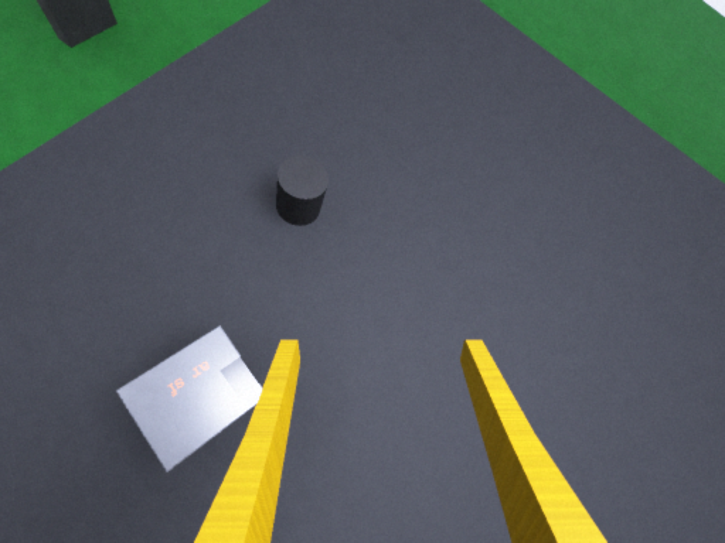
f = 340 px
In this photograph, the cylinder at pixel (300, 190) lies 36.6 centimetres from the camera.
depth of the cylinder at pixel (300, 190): 36.6 centimetres
